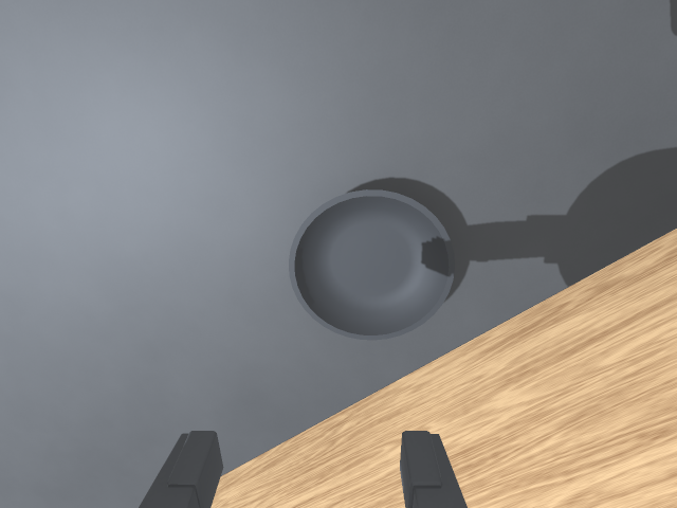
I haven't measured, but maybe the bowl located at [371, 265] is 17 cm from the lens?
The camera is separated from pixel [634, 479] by 32 cm.
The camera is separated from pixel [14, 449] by 29 cm.
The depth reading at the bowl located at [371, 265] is 21 cm.
